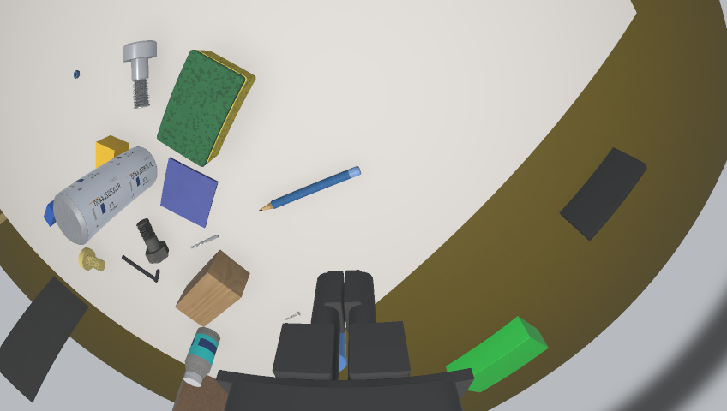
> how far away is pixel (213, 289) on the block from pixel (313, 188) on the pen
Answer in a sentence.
From pixel (313, 188) on the pen to pixel (213, 289) on the block it is 0.178 m.
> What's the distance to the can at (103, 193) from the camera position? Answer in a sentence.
Measured from the camera, the can at (103, 193) is 0.172 m away.
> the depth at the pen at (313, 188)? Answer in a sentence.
The distance between the lens and the pen at (313, 188) is 0.281 m.
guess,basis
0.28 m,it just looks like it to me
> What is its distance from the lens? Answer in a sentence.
Seen from the camera, the pen at (313, 188) lies at a depth of 0.281 m.
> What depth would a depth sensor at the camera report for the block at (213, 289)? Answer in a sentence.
The camera sees the block at (213, 289) at a depth of 0.294 m.
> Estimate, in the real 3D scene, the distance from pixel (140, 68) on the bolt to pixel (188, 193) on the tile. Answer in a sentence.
The Euclidean distance from pixel (140, 68) on the bolt to pixel (188, 193) on the tile measures 0.153 m.
